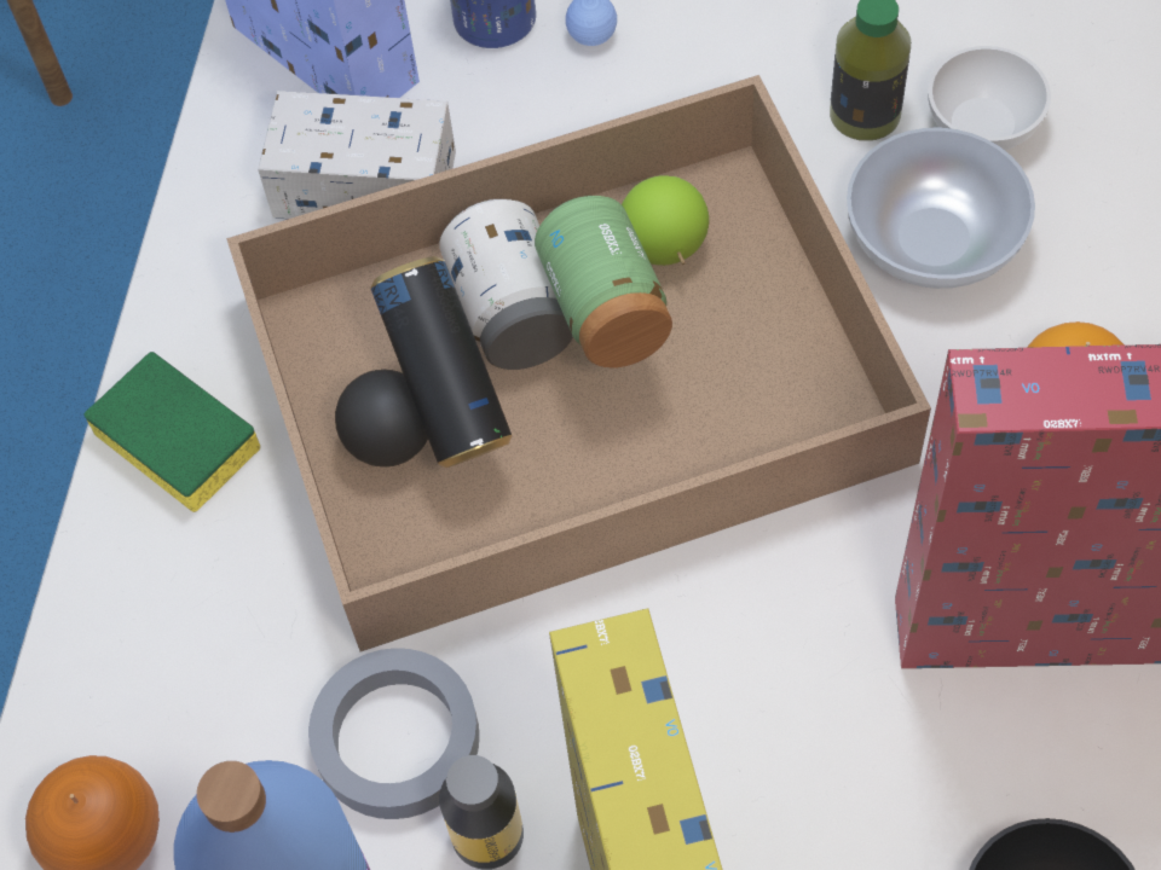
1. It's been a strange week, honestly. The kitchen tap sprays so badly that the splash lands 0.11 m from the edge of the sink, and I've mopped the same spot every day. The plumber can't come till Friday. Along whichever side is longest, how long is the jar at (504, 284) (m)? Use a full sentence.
The overall length of the jar at (504, 284) works out to 0.12 m.
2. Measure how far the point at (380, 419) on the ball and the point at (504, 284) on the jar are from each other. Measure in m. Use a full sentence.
The straight-line distance between the point at (380, 419) on the ball and the point at (504, 284) on the jar is 0.13 m.
